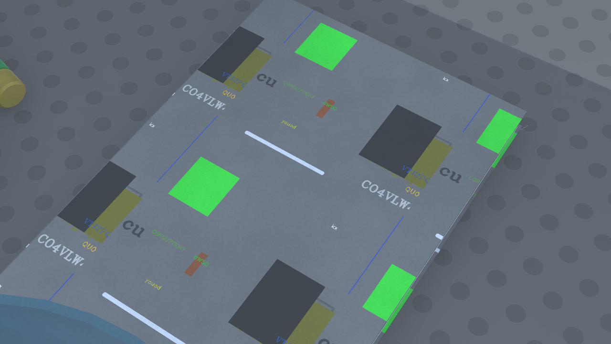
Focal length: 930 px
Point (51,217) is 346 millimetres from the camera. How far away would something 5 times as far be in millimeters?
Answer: 1730
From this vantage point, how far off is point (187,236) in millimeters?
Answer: 330
